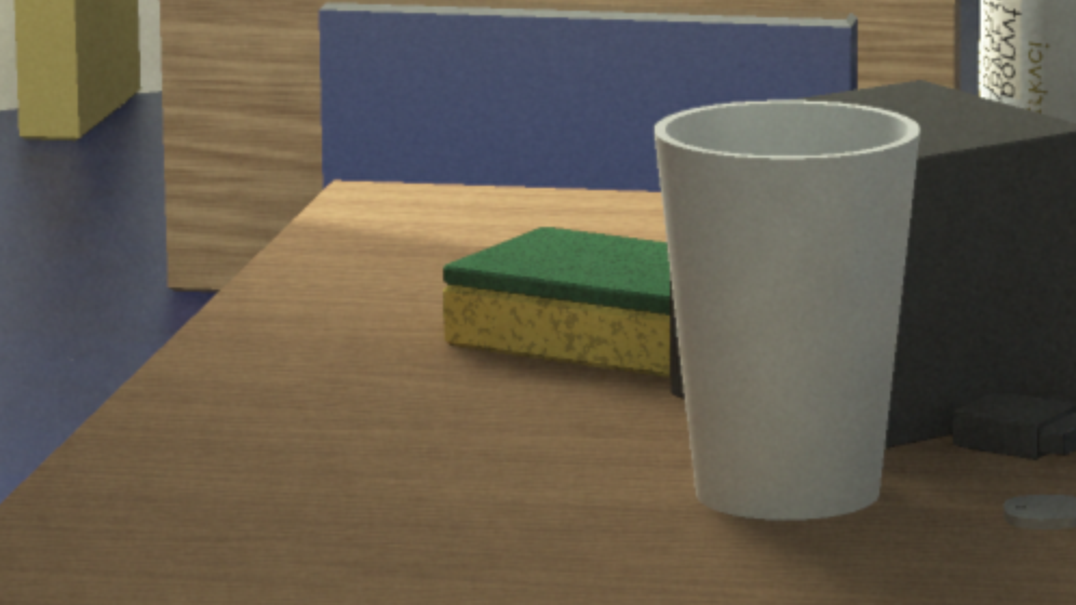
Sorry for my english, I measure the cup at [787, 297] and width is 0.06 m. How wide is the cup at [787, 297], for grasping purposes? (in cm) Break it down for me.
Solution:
Real size = 6.0 cm (from the question)
So the width is 6.0 cm.
